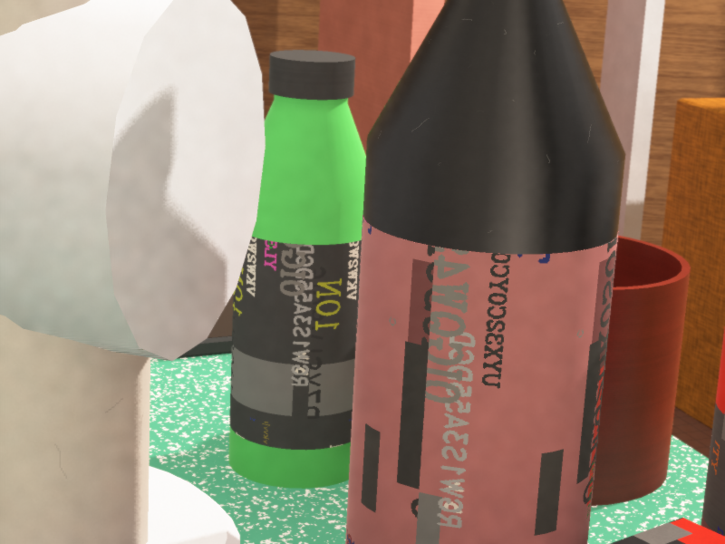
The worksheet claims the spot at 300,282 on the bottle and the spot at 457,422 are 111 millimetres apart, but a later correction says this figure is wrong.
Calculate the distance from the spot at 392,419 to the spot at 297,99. 158 millimetres
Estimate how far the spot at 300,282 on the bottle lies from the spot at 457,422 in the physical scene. 146 millimetres
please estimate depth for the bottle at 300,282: 528 millimetres
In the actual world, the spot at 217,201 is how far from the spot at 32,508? 92 millimetres
